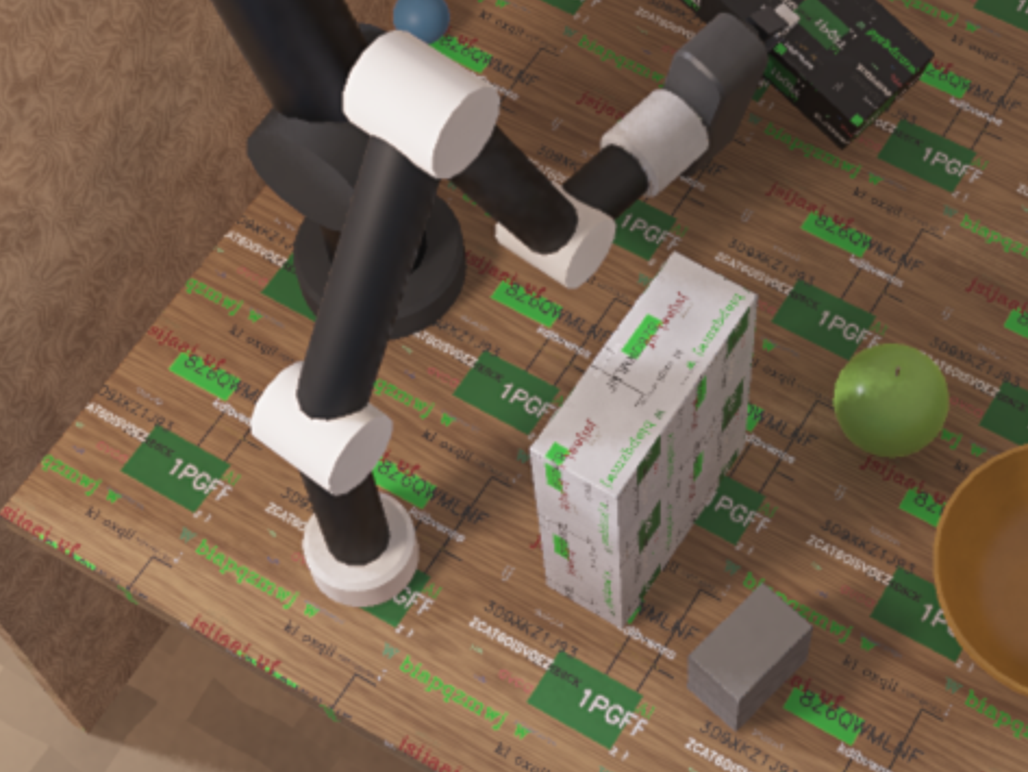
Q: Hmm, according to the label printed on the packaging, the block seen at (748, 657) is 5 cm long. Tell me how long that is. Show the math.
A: Real span ≈ 5.0 cm (as stated)
So the length is 5.0 cm.
